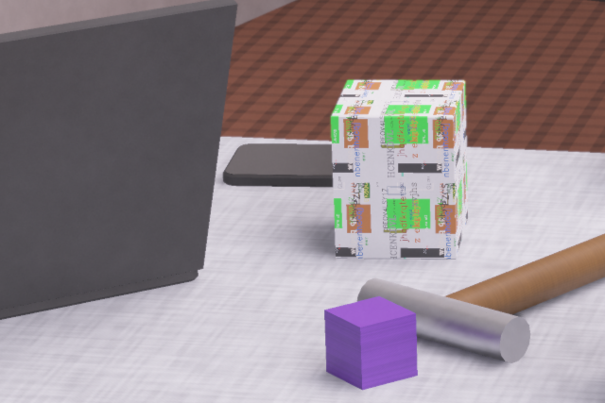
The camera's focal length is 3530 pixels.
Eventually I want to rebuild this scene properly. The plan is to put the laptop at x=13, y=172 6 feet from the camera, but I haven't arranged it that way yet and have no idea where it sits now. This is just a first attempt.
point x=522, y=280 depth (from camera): 7 feet.
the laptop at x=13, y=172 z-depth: 7 feet.
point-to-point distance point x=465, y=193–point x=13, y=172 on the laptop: 1 foot.
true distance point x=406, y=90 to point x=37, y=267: 1 foot.
